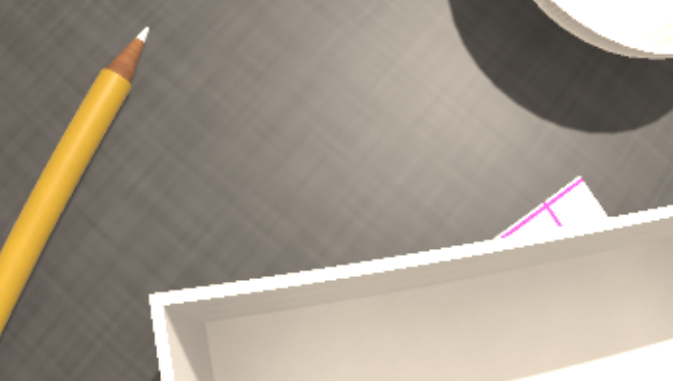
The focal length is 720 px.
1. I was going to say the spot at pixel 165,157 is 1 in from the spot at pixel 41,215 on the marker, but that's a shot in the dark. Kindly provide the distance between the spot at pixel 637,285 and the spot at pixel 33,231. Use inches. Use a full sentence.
A straight line from the spot at pixel 637,285 to the spot at pixel 33,231 would be 8.2 in long.
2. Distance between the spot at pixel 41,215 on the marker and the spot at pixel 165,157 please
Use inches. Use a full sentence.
The vector from the spot at pixel 41,215 on the marker to the spot at pixel 165,157 has a length of 1.9 in.
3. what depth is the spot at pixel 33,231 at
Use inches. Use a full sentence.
The distance from the camera to the spot at pixel 33,231 is 8.8 in.
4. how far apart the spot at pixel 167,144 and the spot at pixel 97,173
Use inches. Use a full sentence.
As the crow flies, the spot at pixel 167,144 to the spot at pixel 97,173 is 1 in.
